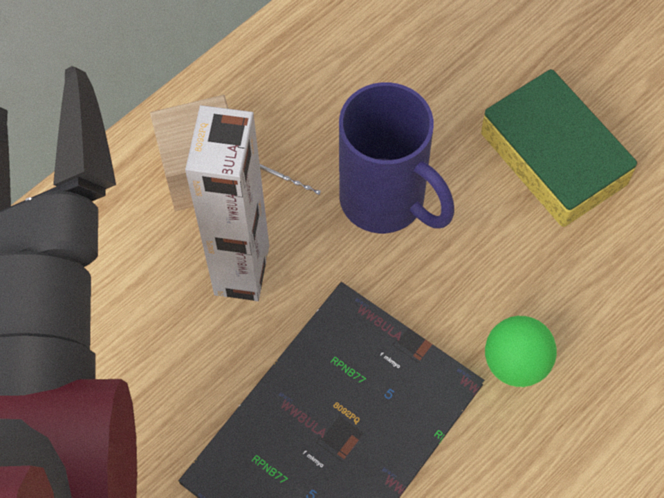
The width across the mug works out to 2.7 in.
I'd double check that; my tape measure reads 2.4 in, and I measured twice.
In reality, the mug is 2.4 in wide.
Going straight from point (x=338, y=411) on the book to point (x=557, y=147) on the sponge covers 9.5 in.
